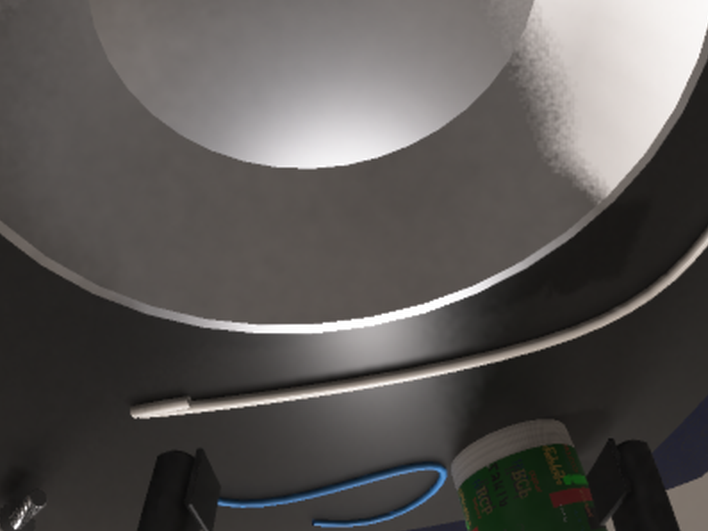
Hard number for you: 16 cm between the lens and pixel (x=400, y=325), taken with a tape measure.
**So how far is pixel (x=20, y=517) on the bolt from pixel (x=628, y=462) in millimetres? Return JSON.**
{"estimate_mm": 273}

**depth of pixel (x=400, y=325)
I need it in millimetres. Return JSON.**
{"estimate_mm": 160}

